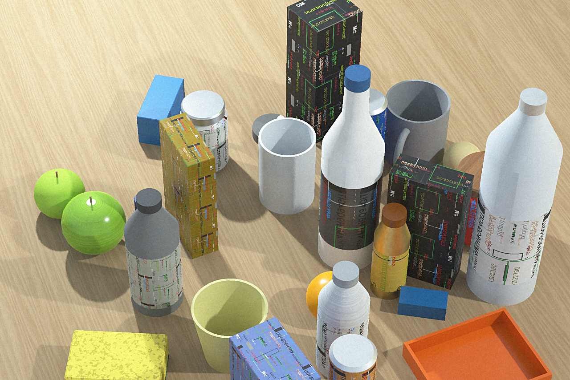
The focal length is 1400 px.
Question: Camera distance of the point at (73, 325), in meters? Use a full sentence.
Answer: Relative to the camera, the point at (73, 325) sits at a depth of 1.72 m.

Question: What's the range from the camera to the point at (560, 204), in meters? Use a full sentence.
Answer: The depth of the point at (560, 204) is 1.87 m.

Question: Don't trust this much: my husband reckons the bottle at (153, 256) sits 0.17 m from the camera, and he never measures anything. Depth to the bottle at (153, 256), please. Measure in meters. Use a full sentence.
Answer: Along the camera's viewing axis, the bottle at (153, 256) is 1.65 m out.

